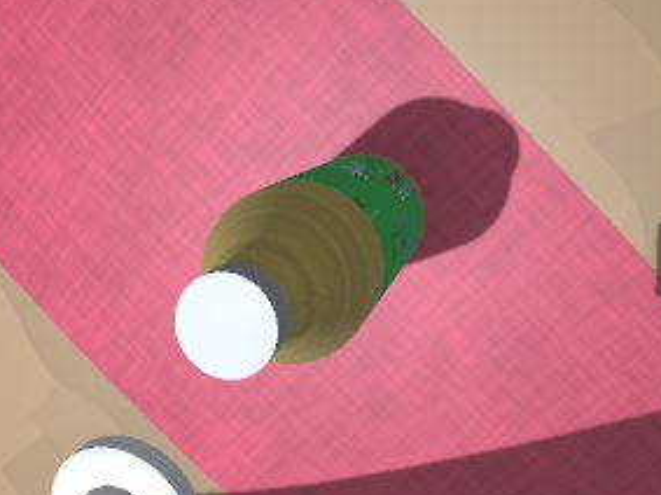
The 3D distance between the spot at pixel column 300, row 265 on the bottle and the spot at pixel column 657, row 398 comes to 9 inches.
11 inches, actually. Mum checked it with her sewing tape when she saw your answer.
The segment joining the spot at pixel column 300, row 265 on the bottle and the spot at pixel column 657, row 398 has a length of 11 inches.
